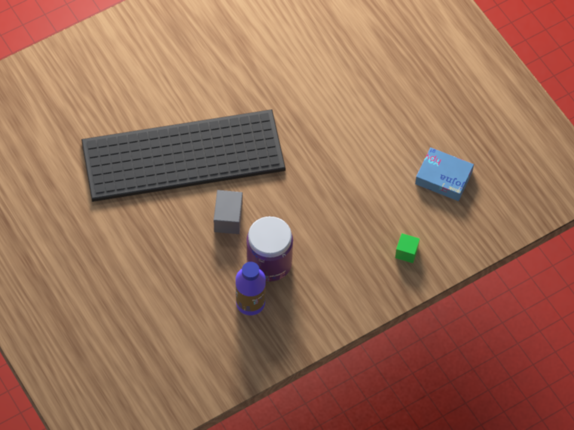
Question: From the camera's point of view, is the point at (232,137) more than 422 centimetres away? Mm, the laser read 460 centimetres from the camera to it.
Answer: yes

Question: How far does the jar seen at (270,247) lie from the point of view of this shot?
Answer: 433 centimetres

